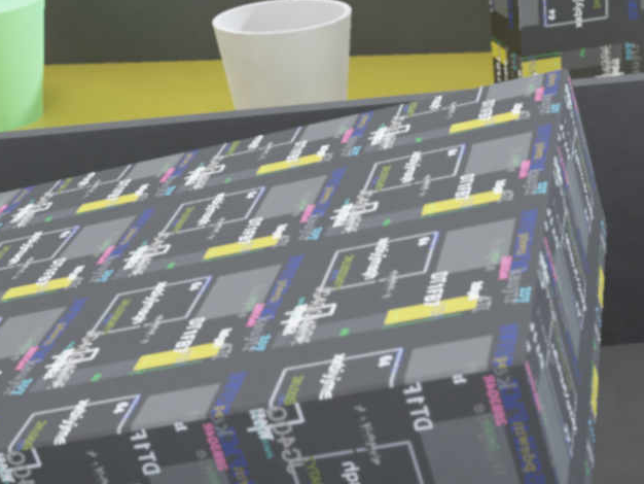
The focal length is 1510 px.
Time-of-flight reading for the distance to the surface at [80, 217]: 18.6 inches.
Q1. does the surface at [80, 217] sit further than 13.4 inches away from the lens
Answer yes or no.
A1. Yes.

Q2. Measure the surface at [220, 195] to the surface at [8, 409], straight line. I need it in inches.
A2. 4.8

